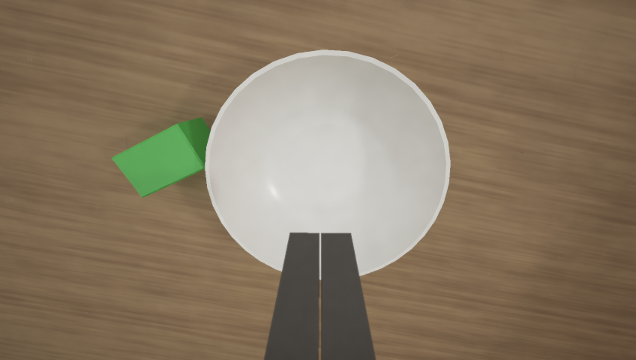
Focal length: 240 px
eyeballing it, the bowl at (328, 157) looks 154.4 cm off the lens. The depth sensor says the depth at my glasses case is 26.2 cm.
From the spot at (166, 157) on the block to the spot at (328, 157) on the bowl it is 13.8 cm.
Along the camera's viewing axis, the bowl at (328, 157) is 23.5 cm out.
